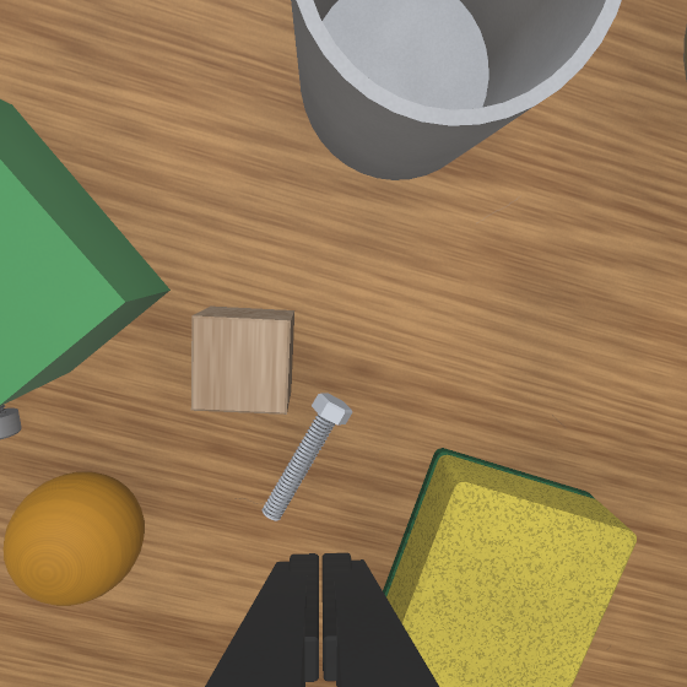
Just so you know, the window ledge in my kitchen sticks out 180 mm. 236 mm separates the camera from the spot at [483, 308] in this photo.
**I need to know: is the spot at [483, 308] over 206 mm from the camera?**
yep

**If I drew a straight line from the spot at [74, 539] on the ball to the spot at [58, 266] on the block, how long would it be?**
~100 mm

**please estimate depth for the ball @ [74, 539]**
~195 mm

